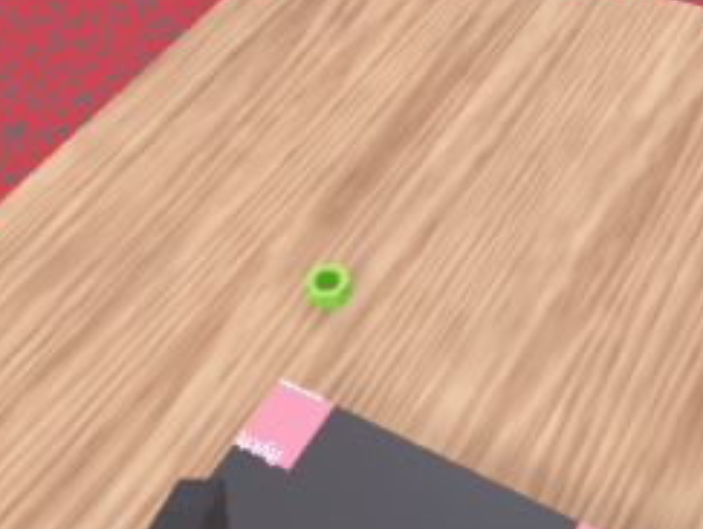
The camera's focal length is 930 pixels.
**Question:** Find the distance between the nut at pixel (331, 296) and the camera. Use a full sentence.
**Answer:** The camera is separated from the nut at pixel (331, 296) by 299 mm.

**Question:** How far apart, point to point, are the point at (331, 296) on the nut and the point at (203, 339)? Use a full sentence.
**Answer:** Between the point at (331, 296) on the nut and the point at (203, 339), the distance is 44 mm.

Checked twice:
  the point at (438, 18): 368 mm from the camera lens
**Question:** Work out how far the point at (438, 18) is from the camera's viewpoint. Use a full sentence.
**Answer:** Seen from the camera, the point at (438, 18) lies at a depth of 368 mm.

